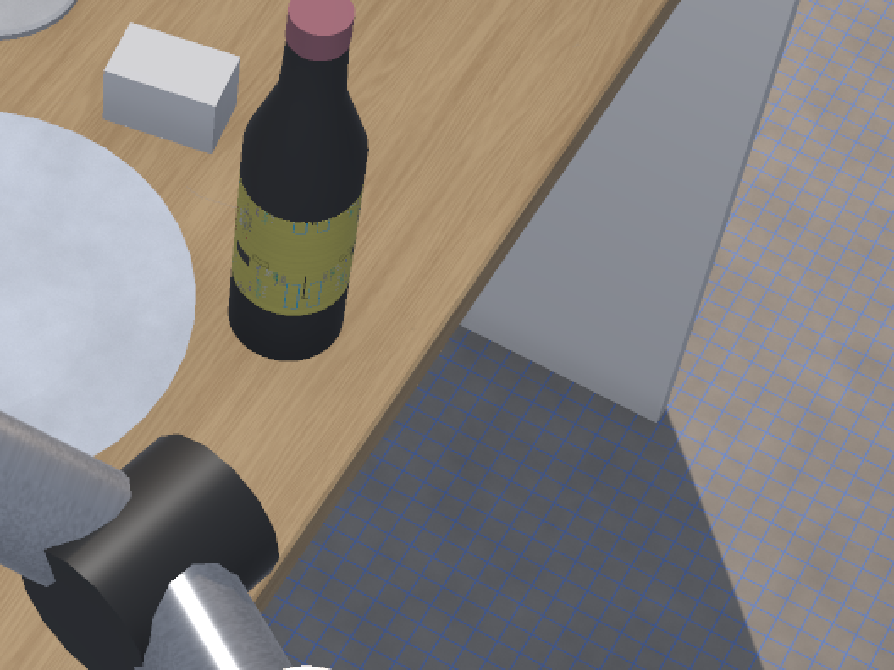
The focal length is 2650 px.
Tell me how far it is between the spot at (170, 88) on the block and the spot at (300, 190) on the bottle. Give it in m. 0.19
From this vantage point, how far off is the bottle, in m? 1.24
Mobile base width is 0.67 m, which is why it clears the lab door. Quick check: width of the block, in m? 0.07
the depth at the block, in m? 1.41
